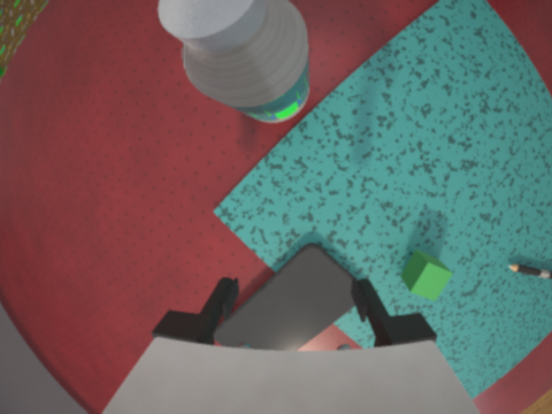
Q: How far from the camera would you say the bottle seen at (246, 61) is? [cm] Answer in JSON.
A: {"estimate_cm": 7.8}
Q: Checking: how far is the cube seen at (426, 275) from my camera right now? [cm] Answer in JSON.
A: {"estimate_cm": 16.7}
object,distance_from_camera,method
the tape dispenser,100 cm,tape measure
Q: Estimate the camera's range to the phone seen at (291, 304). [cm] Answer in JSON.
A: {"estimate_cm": 20.7}
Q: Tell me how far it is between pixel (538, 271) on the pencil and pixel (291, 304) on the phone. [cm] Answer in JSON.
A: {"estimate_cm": 26.3}
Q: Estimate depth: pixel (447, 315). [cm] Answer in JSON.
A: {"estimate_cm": 20}
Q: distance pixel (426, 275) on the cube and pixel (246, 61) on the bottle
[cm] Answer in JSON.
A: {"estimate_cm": 18}
